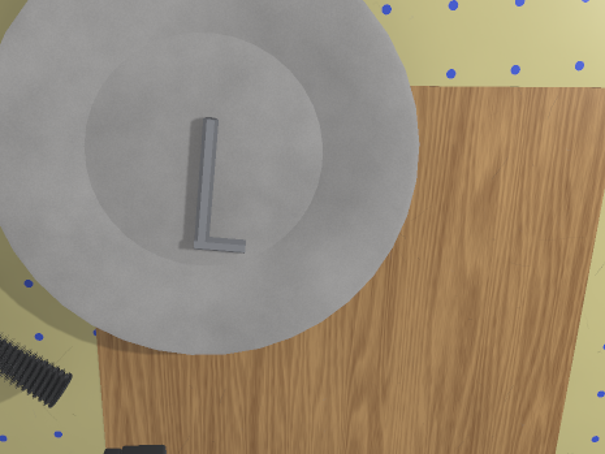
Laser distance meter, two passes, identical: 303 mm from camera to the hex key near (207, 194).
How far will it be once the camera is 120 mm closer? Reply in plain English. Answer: That would be 183 mm.
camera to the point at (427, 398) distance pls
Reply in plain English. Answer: In camera coordinates, the point at (427, 398) has a depth of 362 mm.
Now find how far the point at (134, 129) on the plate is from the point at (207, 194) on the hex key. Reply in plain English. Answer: Taking depth into account, the point at (207, 194) on the hex key and the point at (134, 129) on the plate are 44 mm apart.
